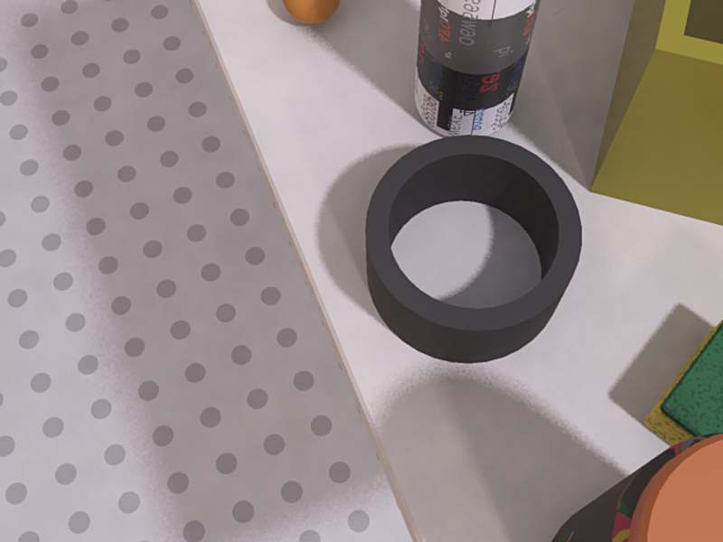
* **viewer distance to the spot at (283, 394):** 108.1 cm
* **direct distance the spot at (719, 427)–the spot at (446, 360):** 12.3 cm
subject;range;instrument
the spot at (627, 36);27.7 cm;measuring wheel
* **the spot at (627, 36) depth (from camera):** 27.7 cm
